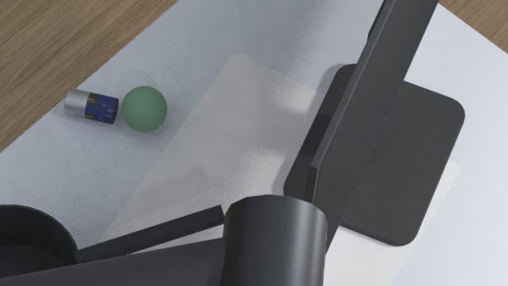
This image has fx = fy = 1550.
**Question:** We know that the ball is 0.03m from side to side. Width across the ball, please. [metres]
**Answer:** 0.03m

